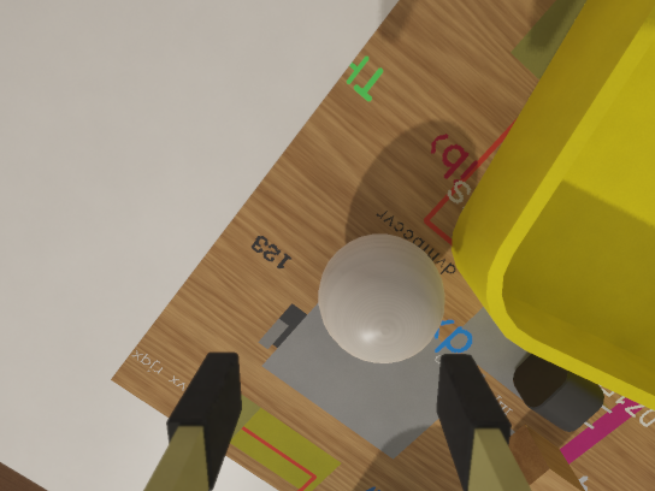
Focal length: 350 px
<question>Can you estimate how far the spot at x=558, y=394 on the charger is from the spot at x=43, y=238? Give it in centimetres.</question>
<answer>It comes to 27.9 centimetres.</answer>
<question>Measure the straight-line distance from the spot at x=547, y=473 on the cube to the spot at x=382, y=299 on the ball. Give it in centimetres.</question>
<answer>I'd say 14.5 centimetres.</answer>
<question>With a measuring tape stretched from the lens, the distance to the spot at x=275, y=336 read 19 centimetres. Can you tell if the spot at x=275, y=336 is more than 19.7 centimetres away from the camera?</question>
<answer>No</answer>
